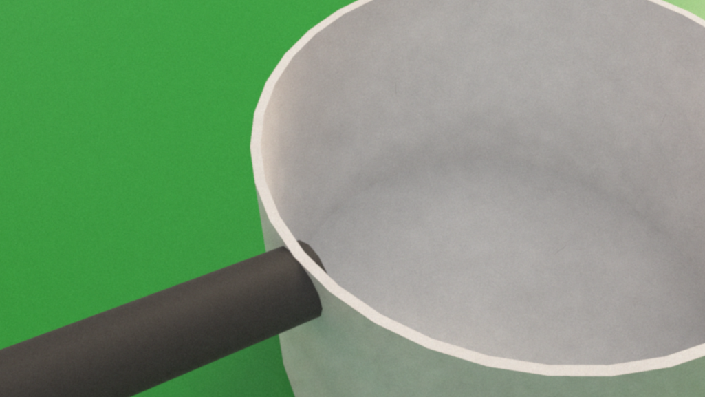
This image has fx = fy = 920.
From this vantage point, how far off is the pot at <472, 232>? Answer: about 36.7 centimetres
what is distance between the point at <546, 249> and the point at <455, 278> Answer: about 3.9 centimetres
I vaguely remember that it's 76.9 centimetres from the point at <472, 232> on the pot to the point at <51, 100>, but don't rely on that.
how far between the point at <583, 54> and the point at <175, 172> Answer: about 17.6 centimetres
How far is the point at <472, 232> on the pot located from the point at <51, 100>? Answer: about 20.6 centimetres
